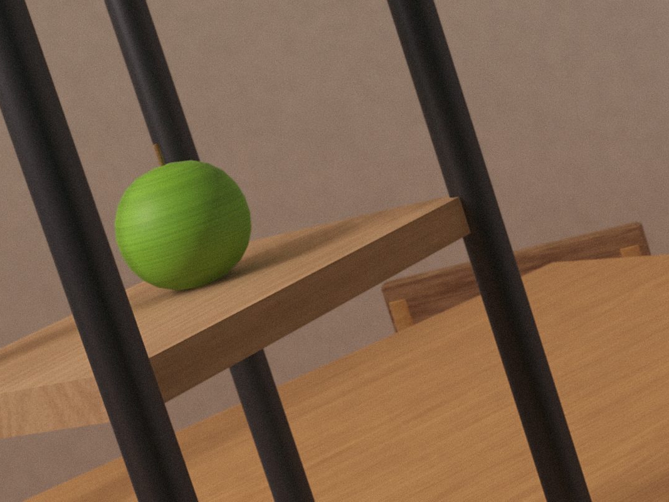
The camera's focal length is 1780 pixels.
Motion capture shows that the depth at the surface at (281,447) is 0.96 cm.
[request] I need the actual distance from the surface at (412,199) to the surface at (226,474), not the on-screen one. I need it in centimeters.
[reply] 279.8 cm
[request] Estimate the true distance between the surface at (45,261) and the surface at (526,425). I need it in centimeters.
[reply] 322.9 cm
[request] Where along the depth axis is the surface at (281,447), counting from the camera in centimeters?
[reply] I think there's been a mix-up: it looks like 93.6 cm, not 0.96 cm.
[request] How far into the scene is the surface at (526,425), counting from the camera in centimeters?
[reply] 83.4 cm
